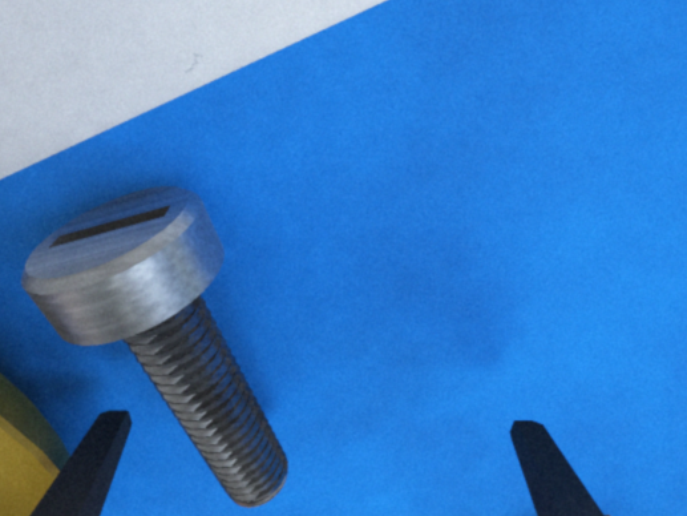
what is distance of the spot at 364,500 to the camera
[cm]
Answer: 18.4 cm
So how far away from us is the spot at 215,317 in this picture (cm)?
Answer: 13.2 cm
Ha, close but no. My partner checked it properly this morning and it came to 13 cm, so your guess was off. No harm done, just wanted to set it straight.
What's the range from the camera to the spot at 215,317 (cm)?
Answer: 13 cm
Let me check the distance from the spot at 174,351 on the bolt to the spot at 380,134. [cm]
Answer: 6.5 cm
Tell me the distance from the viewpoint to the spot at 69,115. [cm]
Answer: 9.8 cm
